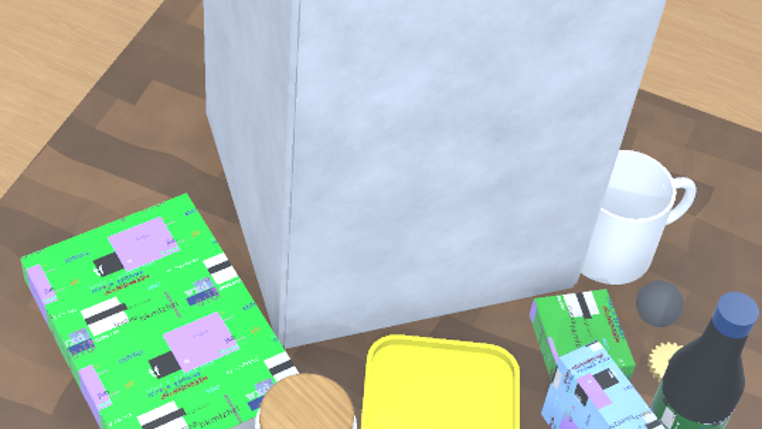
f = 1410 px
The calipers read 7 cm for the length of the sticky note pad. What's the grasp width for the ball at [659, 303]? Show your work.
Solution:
Distance: about 128.5 cm
Edges: (636, 303), (683, 303)
Size in pixels = 683 - 636 = 47 px
Actual size = distance * size in pixels / focal length = 128.5 * 47 / 1410 = 4.3 cm
